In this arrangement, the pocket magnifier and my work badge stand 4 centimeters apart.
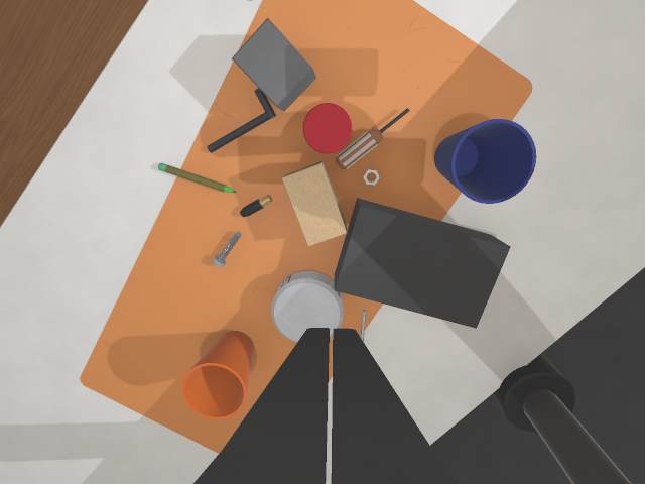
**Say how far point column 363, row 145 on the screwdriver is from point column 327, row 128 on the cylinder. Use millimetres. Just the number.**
80

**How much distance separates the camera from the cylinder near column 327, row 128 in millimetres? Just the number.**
336

